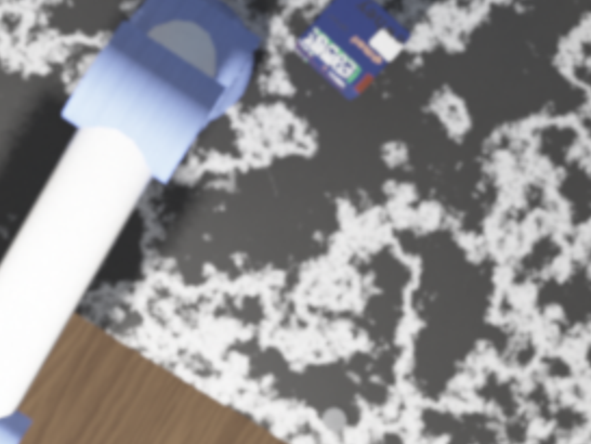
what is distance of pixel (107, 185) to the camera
2.78 meters
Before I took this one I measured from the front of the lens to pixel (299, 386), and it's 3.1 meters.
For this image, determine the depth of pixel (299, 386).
3.1 meters
